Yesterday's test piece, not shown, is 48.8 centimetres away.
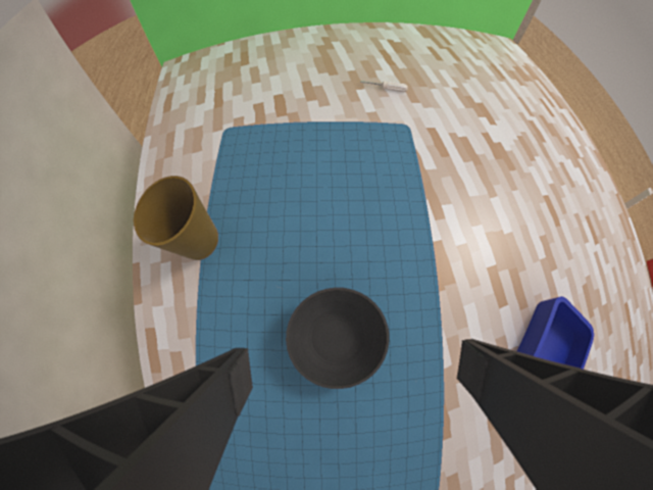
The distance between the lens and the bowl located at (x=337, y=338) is 31.7 centimetres.
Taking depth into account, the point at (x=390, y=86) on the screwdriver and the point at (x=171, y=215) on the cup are 42.9 centimetres apart.
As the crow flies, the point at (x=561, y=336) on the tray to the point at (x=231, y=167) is 59.2 centimetres.
